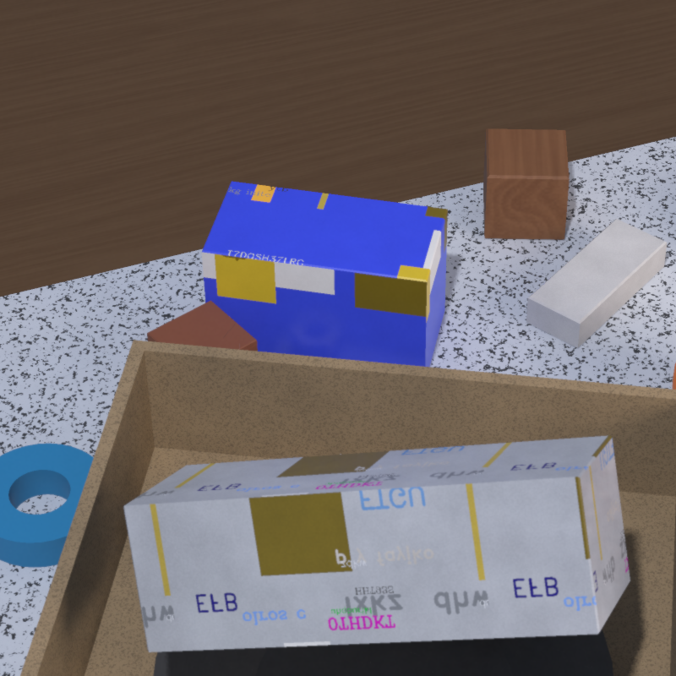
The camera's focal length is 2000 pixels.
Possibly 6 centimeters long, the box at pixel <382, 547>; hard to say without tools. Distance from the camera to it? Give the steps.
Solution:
Physical span: about 21.9 cm
Edges: (133, 567), (623, 533)
Apparent span = sqrt((623 - 133)^2 + (567 - 533)^2) = 491 px
Depth = focal length * physical span / apparent span = 2000 * 21.9 / 491 = 89.2 cm
